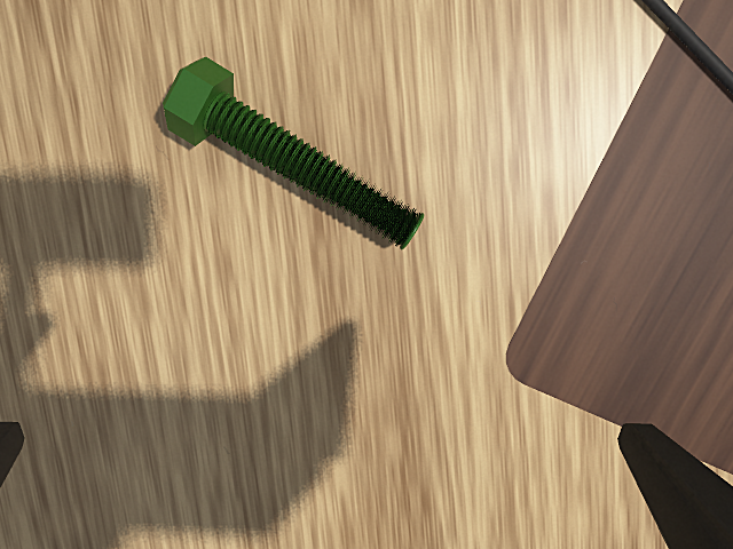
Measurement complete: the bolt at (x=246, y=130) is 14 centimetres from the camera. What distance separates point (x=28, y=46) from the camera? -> around 15.1 centimetres
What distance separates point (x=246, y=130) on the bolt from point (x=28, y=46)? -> around 6.9 centimetres
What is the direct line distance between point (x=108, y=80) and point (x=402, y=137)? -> around 8.3 centimetres
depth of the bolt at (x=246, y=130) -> 14 centimetres
